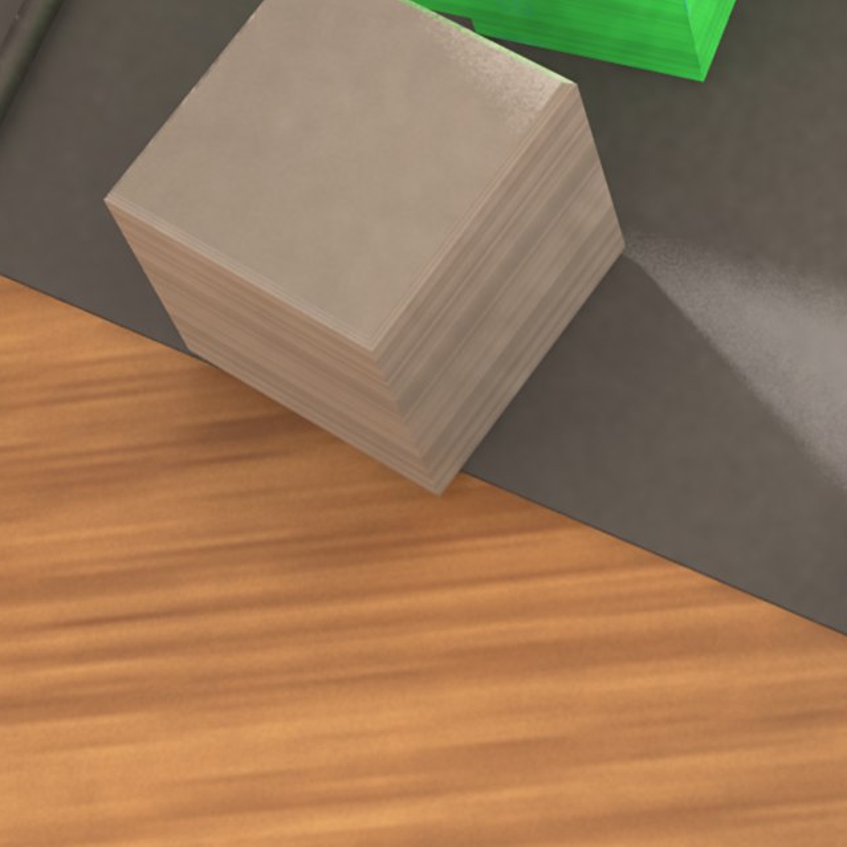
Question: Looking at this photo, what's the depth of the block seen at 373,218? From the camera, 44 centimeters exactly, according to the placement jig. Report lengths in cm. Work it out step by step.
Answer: Distance from the camera ≈ 44.0 cm (your figure)
Answer: 44.0 cm
